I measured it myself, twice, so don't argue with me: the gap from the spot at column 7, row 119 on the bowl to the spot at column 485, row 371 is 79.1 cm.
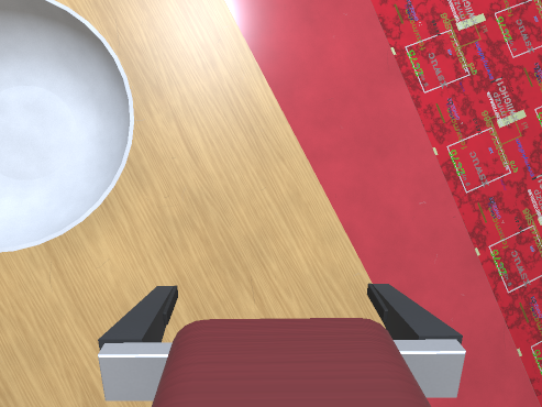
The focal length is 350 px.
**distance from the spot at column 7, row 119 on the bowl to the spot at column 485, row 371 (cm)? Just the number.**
79.1

